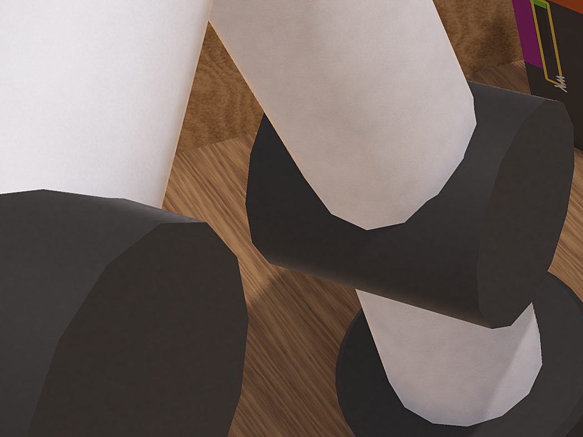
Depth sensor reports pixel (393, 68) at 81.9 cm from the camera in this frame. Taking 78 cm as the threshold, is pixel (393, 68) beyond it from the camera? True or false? True.
